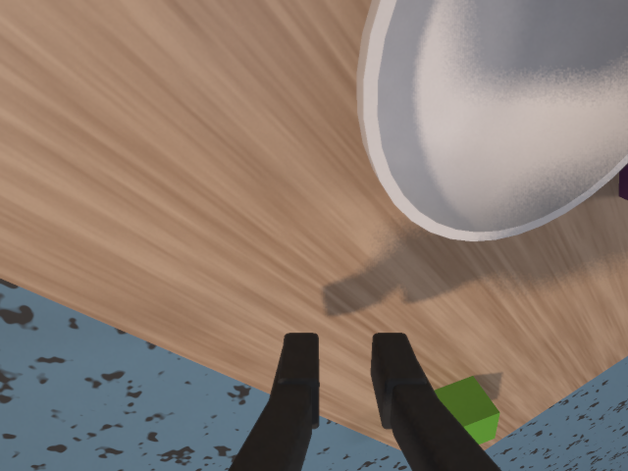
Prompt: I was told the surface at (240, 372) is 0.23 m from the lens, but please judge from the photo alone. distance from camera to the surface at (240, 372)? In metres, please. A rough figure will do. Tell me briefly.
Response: That's 0.15 m.

